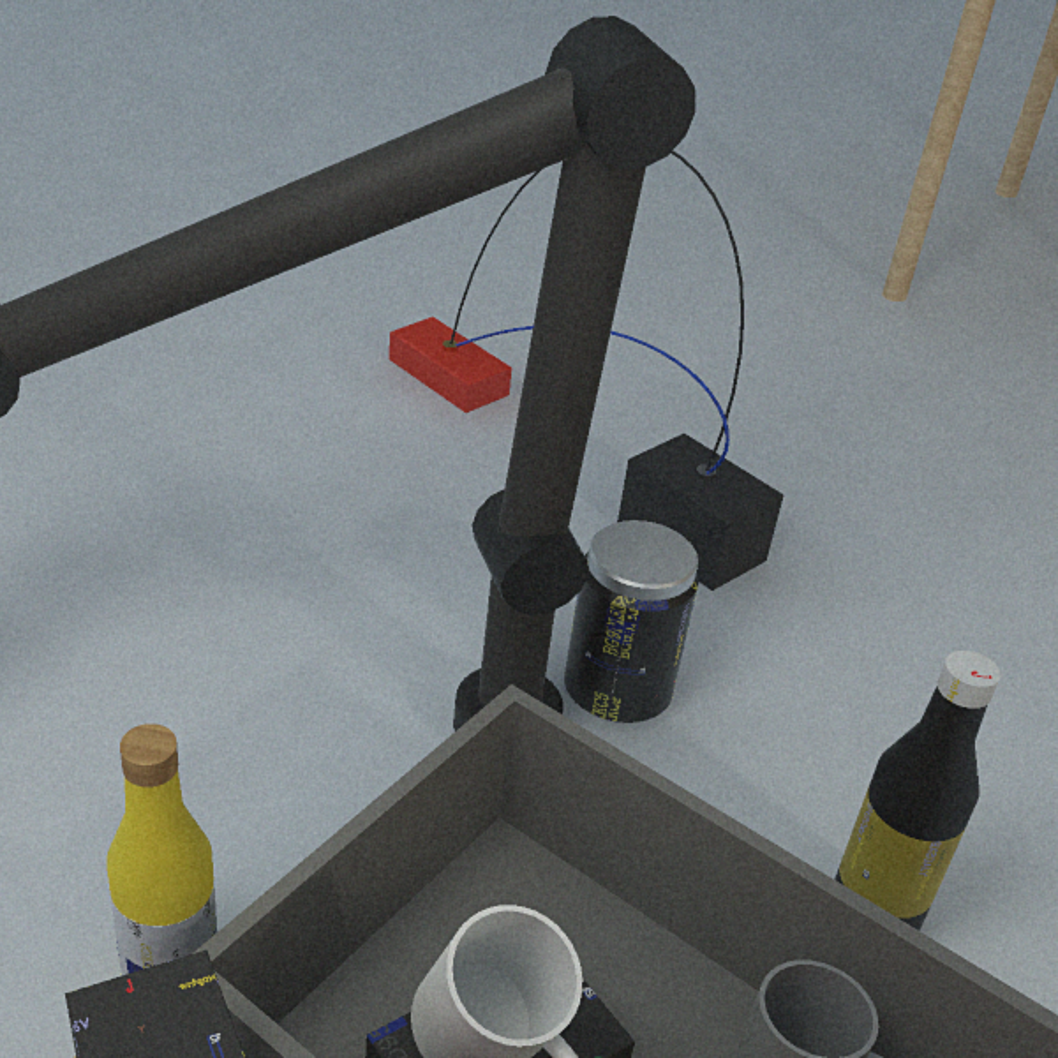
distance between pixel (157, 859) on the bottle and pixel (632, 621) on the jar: 41 centimeters
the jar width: 8.2 centimeters
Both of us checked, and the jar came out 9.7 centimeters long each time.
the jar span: 9.7 centimeters
